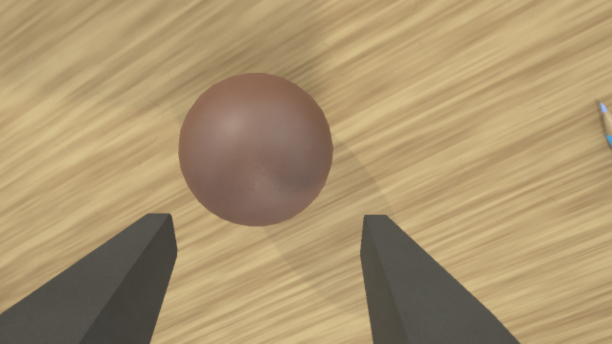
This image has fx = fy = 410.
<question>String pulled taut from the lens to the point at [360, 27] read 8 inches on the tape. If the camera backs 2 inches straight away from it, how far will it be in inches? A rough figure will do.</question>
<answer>10 inches</answer>
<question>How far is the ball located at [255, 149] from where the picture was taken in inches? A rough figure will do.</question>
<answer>about 6 inches</answer>
